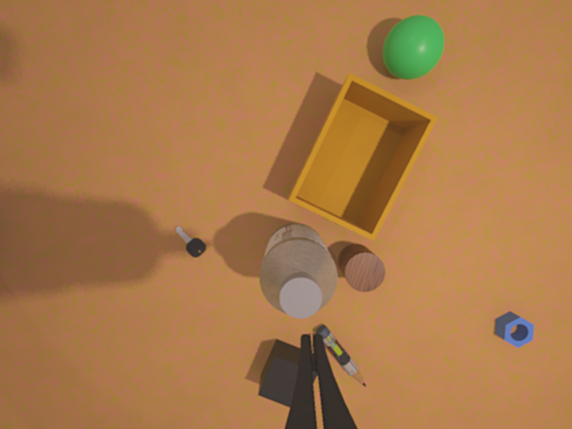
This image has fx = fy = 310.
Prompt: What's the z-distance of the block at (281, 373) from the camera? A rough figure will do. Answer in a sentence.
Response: Relative to the camera, the block at (281, 373) sits at a depth of 34cm.

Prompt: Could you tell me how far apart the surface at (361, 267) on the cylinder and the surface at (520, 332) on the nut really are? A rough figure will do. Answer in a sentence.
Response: The surface at (361, 267) on the cylinder and the surface at (520, 332) on the nut are 22cm apart.

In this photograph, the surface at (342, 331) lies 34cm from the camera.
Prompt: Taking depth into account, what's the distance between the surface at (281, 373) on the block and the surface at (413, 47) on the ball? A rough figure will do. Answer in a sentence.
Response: The segment joining the surface at (281, 373) on the block and the surface at (413, 47) on the ball has a length of 32cm.

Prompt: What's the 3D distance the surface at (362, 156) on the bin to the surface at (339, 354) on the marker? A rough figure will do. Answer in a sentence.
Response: The 3D distance between the surface at (362, 156) on the bin and the surface at (339, 354) on the marker comes to 21cm.

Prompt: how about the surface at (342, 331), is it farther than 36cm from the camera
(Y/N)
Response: N

